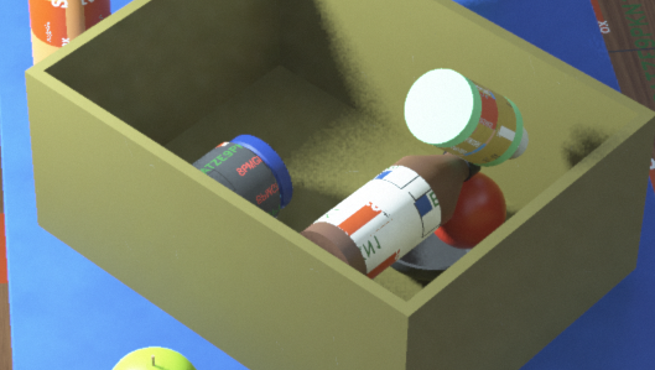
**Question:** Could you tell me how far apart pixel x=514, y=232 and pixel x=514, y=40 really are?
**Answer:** Approximately 0.22 m.

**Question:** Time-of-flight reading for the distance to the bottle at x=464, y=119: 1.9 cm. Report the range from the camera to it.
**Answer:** About 1.9 m, going by the photo. Is 1.9 cm a typo?

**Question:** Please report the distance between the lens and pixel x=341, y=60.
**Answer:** Approximately 2.19 m.

